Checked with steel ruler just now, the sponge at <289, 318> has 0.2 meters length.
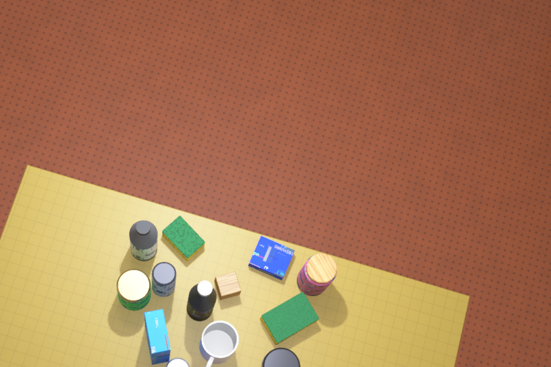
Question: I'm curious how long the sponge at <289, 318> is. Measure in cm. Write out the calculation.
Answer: True span = 20.0 cm, as given
There's nothing to calculate: the length is 20.0 cm.
